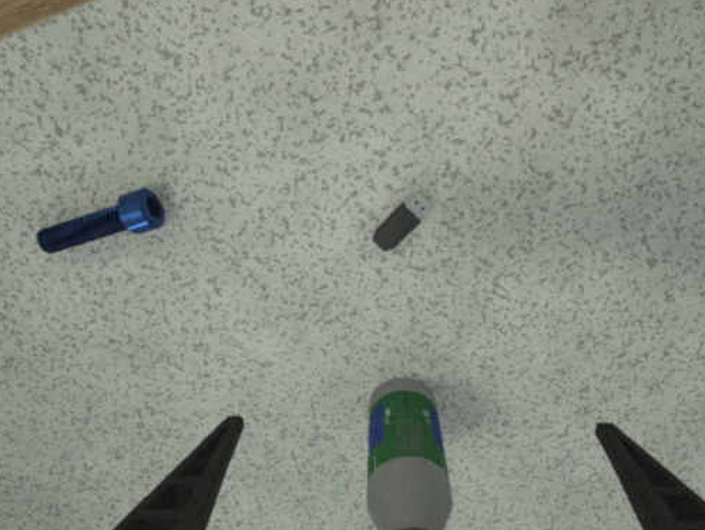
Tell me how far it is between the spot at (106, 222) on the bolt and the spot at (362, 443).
0.239 meters
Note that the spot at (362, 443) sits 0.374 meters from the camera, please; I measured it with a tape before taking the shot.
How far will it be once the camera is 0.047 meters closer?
0.327 meters
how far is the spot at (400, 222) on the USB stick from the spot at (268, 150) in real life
0.089 meters
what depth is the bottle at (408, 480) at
0.264 meters
